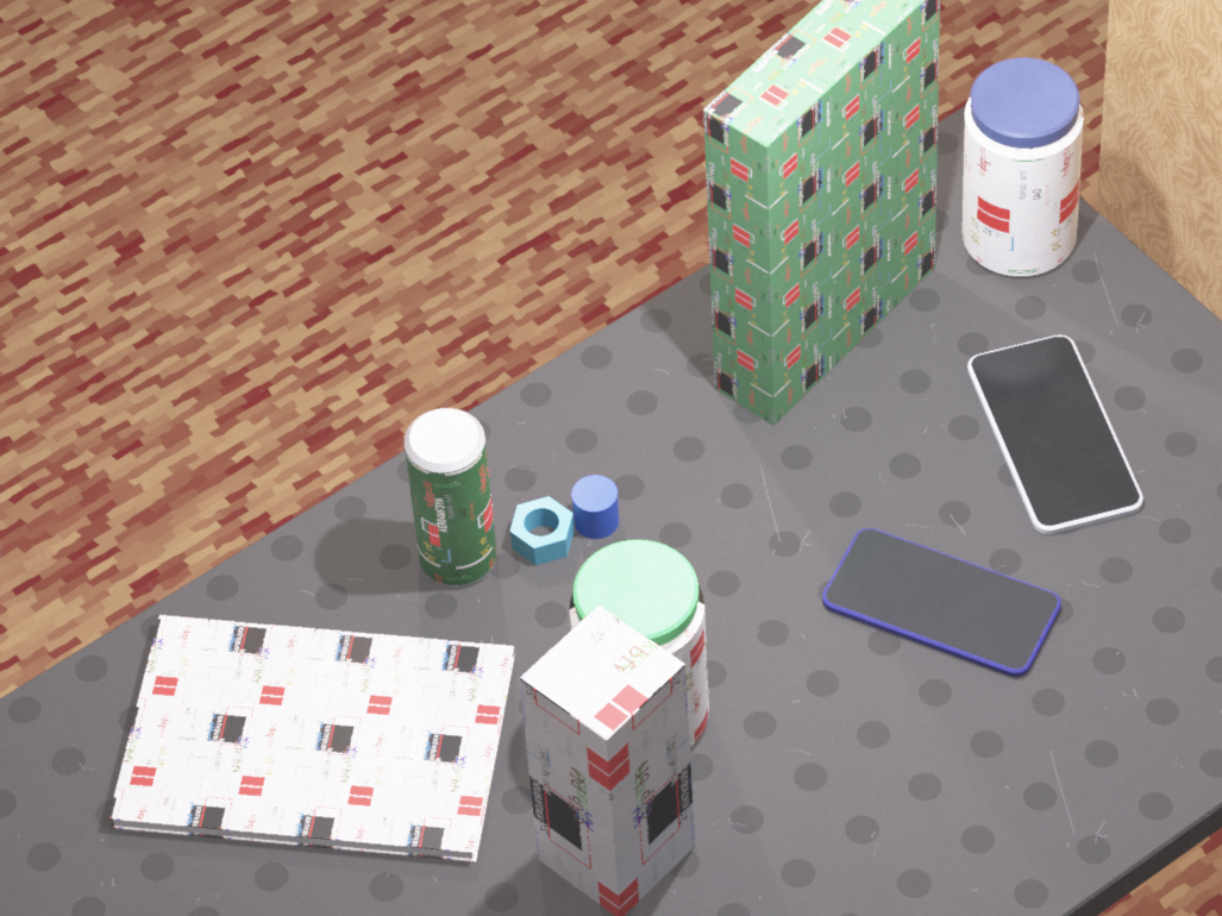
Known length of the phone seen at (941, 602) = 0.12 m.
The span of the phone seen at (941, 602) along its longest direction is 0.12 m.
